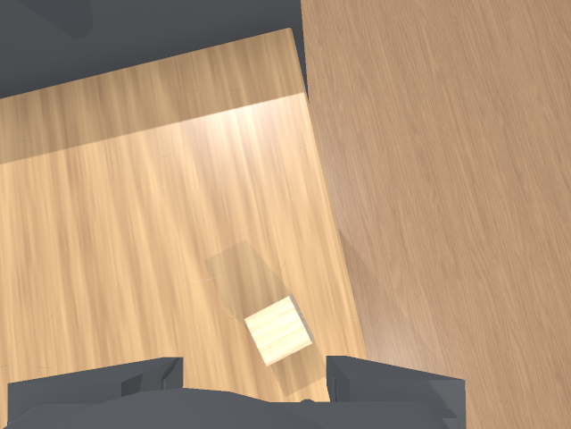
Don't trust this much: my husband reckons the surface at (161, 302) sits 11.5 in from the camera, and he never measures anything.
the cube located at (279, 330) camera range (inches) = 11.6
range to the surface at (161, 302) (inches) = 13.4
